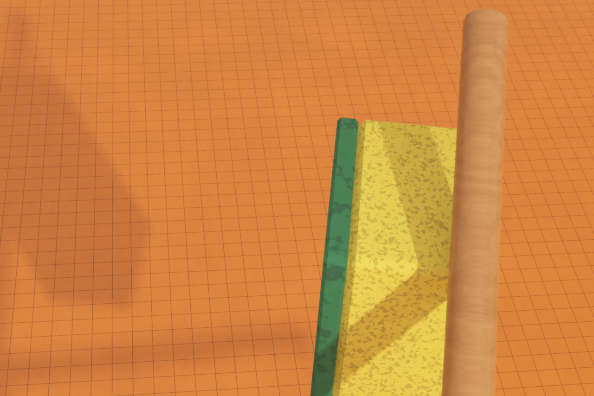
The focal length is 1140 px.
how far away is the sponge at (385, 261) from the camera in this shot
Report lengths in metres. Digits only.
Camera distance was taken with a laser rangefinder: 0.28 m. 0.28
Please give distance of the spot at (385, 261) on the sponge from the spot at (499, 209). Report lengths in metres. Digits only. 0.03
